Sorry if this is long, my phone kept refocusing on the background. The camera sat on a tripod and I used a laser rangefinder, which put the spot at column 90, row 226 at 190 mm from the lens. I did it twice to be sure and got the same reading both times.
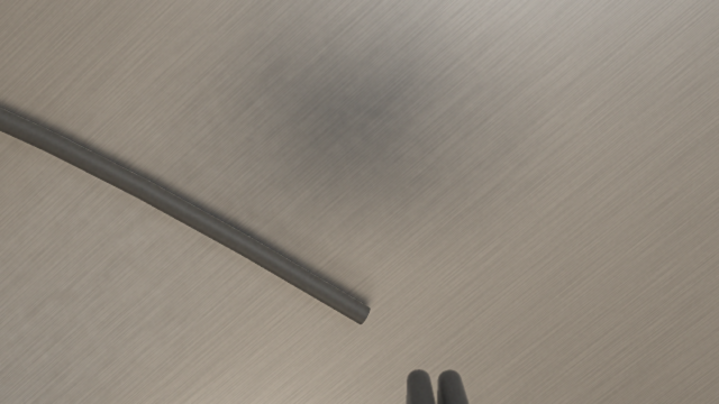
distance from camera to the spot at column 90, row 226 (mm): 190
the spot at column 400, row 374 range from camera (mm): 204
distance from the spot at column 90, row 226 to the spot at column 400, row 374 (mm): 103
